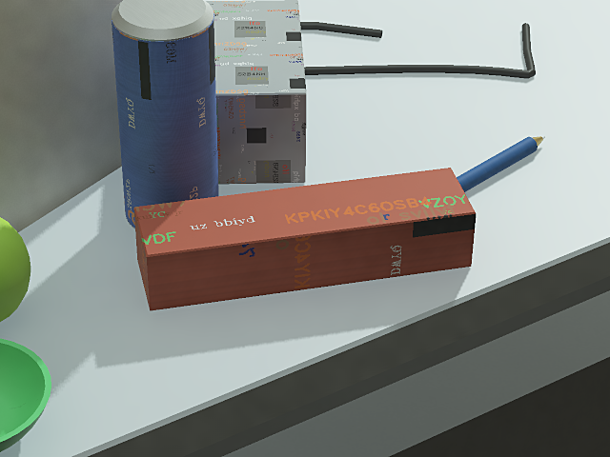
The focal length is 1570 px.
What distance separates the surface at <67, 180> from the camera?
89.7 centimetres
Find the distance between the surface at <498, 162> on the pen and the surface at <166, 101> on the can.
21.8 centimetres
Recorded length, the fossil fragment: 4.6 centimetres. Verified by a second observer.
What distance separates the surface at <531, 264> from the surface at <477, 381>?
49 centimetres
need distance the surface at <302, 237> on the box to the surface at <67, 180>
15.9 centimetres
